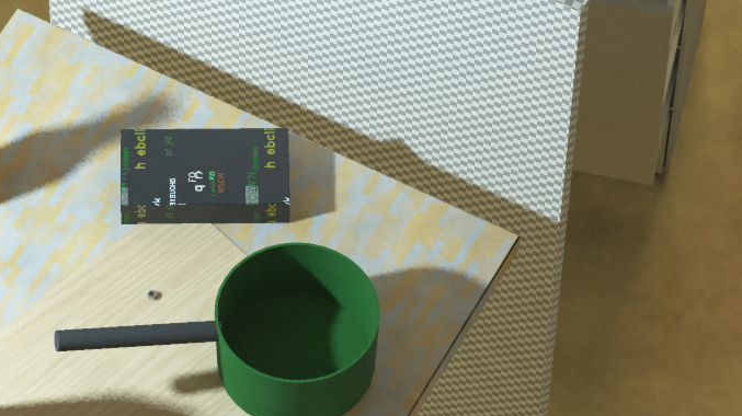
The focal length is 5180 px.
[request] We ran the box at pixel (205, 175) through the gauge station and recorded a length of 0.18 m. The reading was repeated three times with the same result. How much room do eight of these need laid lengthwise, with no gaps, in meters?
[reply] That comes to 1.44 m.
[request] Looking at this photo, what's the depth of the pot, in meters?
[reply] 5.49 m from the camera.
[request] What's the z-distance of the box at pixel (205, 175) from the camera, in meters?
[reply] Depth: 5.56 m.
